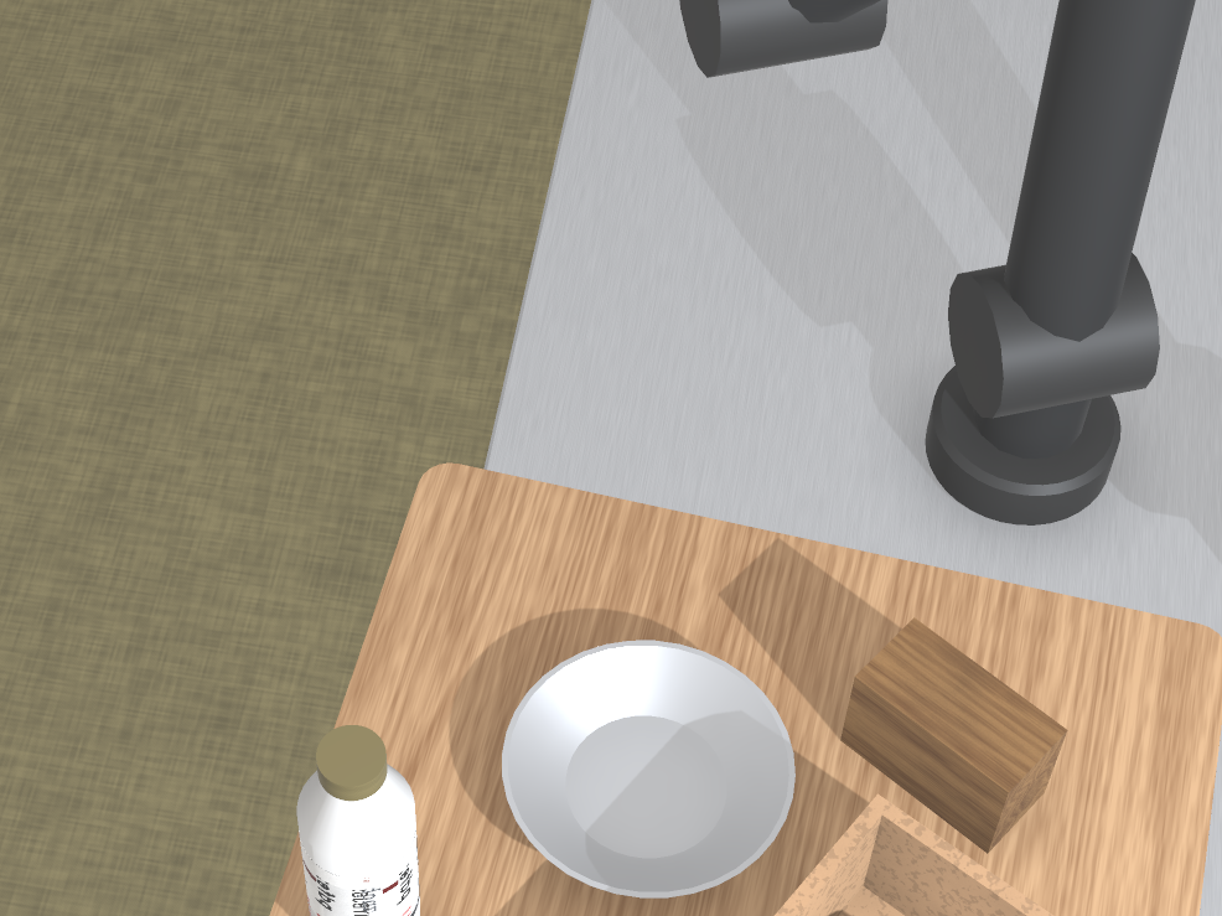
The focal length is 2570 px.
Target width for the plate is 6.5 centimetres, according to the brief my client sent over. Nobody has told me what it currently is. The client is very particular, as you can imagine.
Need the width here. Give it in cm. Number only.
14.1

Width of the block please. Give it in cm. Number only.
10.3

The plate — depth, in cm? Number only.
126.3

